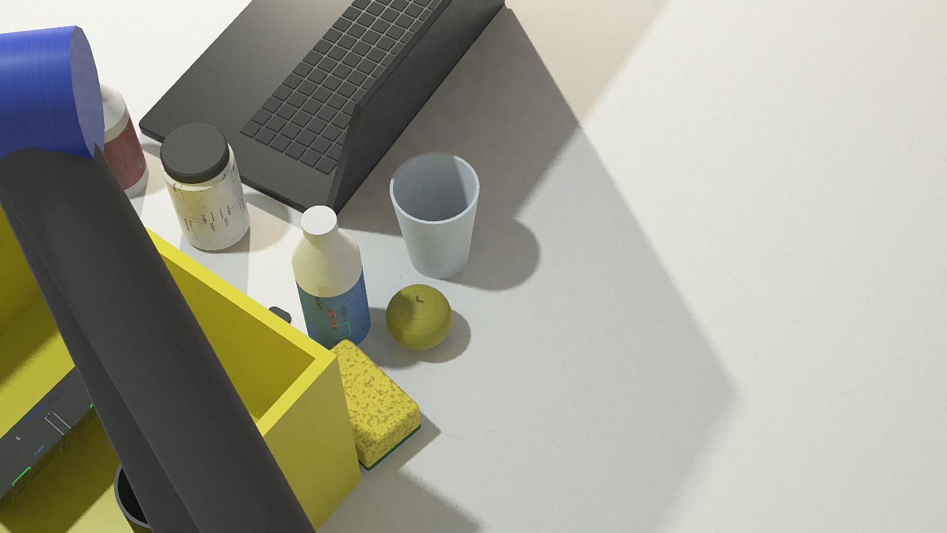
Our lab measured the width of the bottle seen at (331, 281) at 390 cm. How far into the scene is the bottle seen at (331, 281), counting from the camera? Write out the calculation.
390 cm can't be right, so I'll go by the picture.
True size ≈ 5.8 cm
Endpoints: (296, 284), (362, 274)
Size in pixels = √((362 - 296)² + (284 - 274)²) = 67 px
Focal length ≈ 1350 px
Depth = focal length · true size / size in pixels = 1350 · 5.8 / 67 = 116.9 cm
